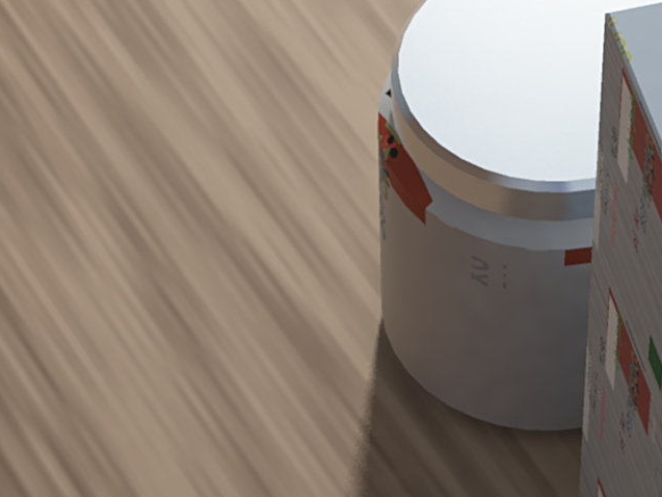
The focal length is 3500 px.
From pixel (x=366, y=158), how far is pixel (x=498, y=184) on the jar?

0.143 meters

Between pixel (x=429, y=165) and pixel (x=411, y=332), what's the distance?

0.069 meters

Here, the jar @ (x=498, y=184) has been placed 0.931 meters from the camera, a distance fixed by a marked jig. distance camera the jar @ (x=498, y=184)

0.931 meters

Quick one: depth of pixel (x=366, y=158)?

1.08 meters

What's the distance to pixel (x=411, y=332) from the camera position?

1.002 meters

